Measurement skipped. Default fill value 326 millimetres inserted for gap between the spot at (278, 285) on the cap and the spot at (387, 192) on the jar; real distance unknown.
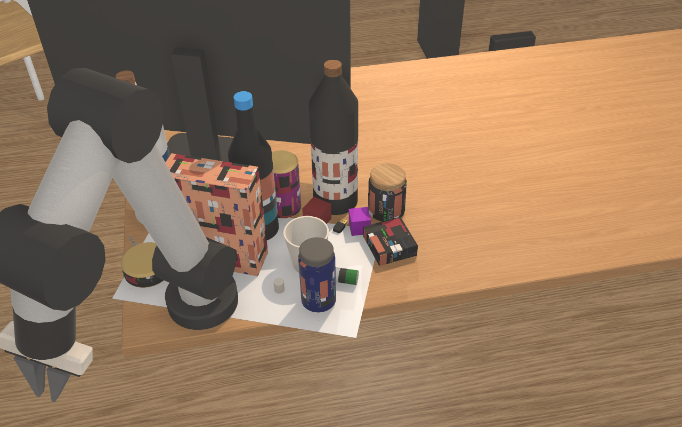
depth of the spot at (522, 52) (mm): 1851
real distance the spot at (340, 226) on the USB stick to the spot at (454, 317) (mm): 1026
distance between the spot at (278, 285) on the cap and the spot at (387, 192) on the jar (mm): 267
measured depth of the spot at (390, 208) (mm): 1382
